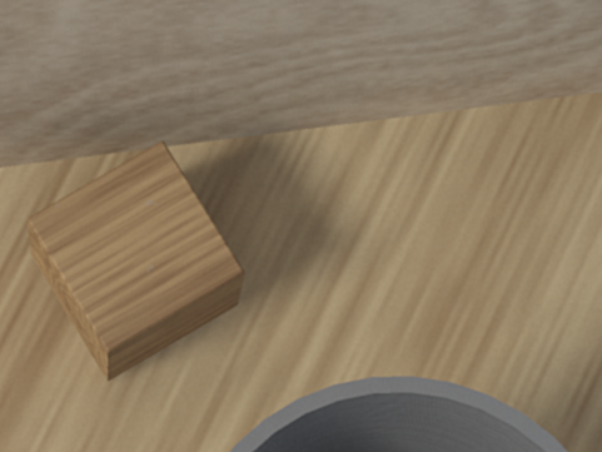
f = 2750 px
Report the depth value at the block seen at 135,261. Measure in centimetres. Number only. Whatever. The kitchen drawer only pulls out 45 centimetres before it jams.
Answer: 56
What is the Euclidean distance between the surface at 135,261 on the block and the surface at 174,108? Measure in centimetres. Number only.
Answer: 3
